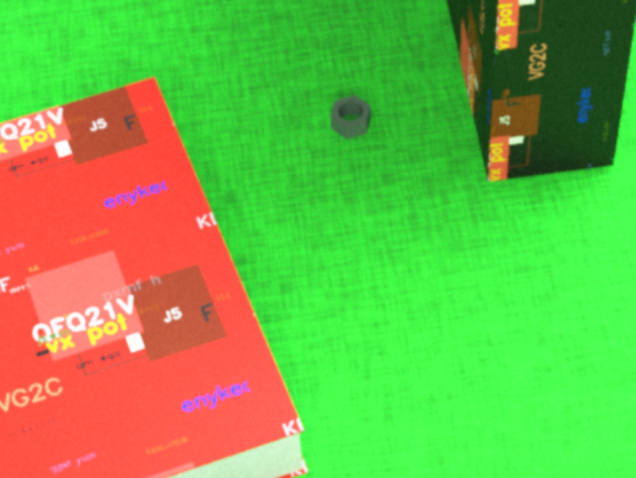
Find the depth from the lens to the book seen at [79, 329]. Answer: around 26.5 inches
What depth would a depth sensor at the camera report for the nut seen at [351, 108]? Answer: around 30.3 inches
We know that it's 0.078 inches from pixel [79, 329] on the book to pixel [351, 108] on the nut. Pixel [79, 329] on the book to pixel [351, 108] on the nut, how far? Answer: I think there's been a mix-up: it looks like 6.8 inches, not 0.078 inches.
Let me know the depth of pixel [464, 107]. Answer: around 30.4 inches
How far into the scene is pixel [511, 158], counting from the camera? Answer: around 29 inches
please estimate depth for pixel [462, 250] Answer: around 28.6 inches
